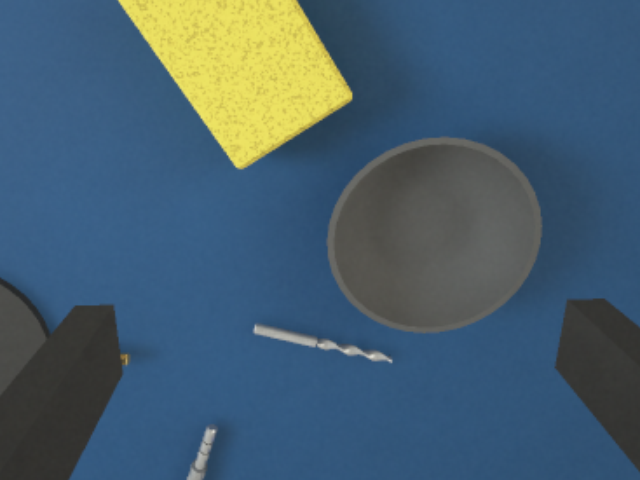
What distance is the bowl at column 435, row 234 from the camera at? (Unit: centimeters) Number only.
22.9
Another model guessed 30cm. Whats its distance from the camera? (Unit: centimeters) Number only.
22.9
